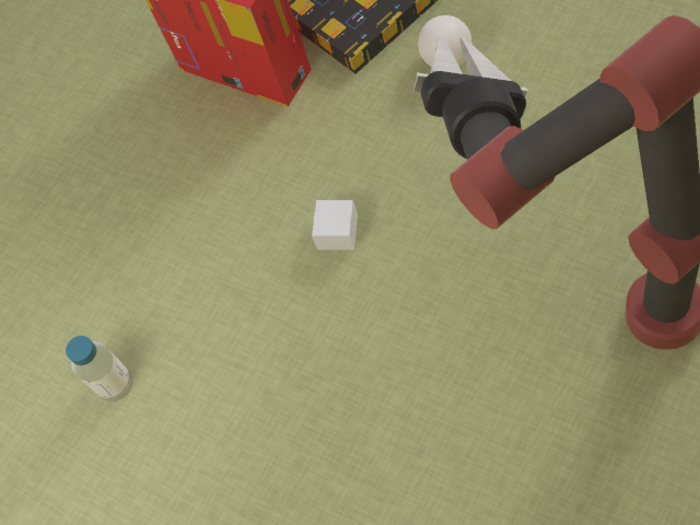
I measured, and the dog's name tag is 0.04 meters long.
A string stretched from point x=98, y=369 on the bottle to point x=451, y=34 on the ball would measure 0.58 meters.
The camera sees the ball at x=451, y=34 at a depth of 1.35 meters.
